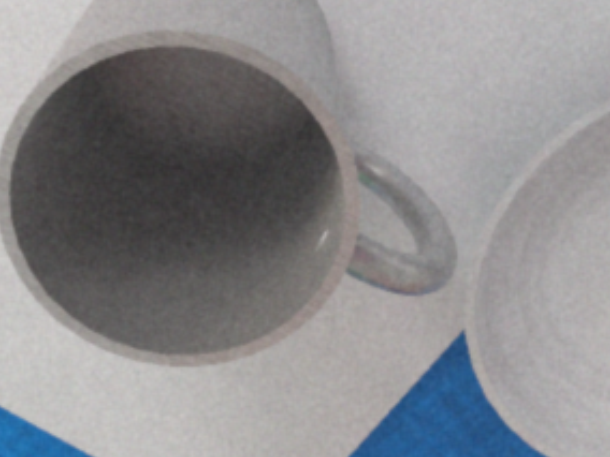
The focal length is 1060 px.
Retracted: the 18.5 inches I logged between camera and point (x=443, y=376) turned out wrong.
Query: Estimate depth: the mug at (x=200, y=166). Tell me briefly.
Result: Estimated at 12.9 inches.
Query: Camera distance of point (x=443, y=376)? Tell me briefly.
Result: Roughly 14.5 inches from the viewpoint.
